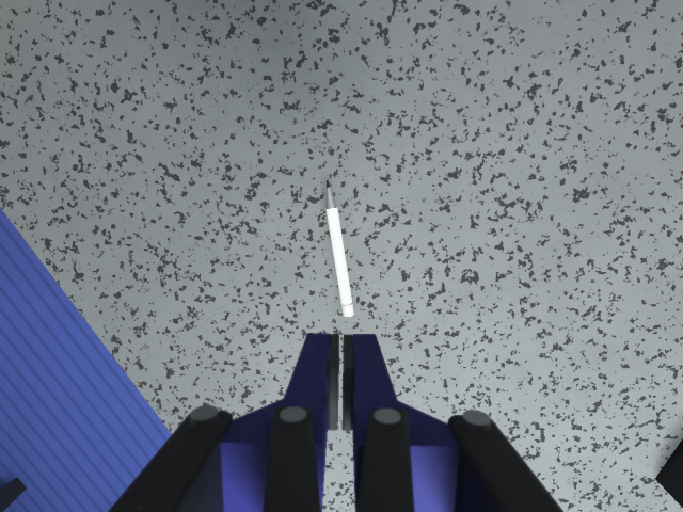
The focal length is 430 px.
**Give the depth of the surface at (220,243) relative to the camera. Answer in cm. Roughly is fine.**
28cm.

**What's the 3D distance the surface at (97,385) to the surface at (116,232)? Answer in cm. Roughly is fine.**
Approximately 106cm.

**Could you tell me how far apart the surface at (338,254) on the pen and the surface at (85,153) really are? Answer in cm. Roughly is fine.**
About 17cm apart.

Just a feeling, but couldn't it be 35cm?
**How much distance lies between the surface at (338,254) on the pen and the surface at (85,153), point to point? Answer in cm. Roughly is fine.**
About 17cm.

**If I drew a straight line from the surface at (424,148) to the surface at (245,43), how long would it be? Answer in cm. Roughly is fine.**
It's about 13cm.

